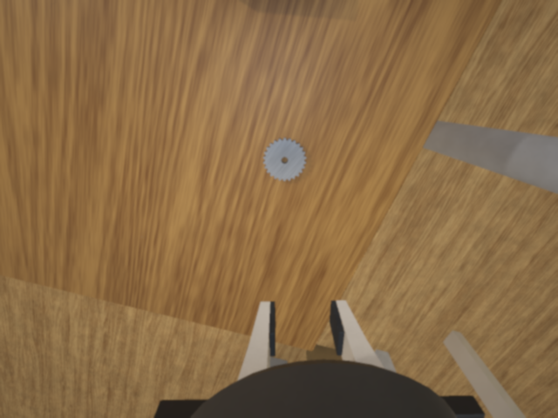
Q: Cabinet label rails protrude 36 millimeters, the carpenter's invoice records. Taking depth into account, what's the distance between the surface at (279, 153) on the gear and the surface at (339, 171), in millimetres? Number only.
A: 80
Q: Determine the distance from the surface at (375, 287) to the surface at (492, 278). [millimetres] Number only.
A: 525
